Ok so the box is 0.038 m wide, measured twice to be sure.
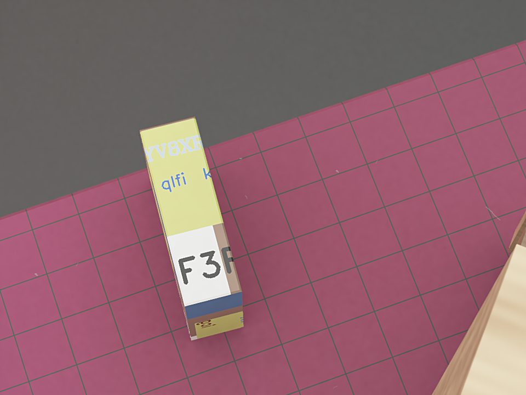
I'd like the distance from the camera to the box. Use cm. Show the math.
Real size: about 3.8 cm (as stated)
Edges: (164, 235), (222, 220)
Size in pixels = sqrt((222 - 164)^2 + (235 - 220)^2) = 60 px
Focal length: about 1520 px
Depth = focal length * real size / size in pixels = 1520 * 3.8 / 60 = 96.3 cm
